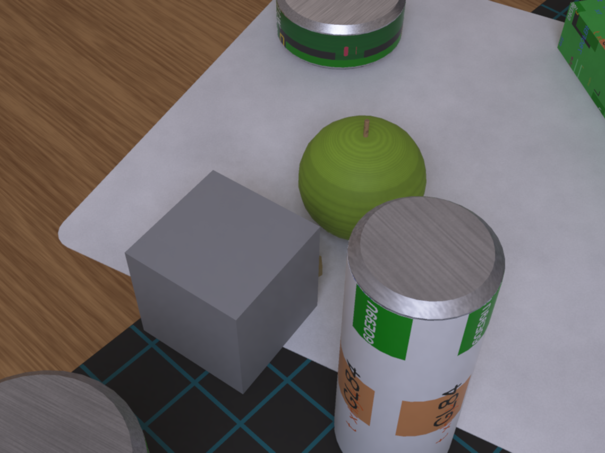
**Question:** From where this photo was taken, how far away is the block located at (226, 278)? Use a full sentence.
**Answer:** Relative to the camera, the block located at (226, 278) sits at a depth of 0.361m.

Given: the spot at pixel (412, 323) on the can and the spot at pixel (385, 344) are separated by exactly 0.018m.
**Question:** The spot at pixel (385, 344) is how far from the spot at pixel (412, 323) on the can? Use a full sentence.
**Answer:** The direct distance between the spot at pixel (412, 323) on the can and the spot at pixel (385, 344) works out to 0.018m.

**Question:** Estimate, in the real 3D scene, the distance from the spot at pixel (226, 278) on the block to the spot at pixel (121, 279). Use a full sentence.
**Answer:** In the real scene, the spot at pixel (226, 278) on the block and the spot at pixel (121, 279) are separated by 1.021m, point to point.

